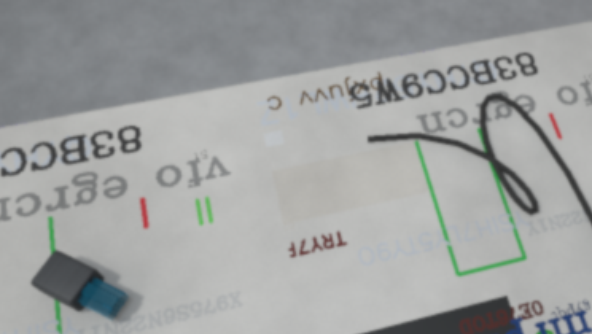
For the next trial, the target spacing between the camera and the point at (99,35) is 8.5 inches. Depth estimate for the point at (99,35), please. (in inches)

51.2 inches

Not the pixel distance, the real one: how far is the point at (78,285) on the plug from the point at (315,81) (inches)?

5.7 inches

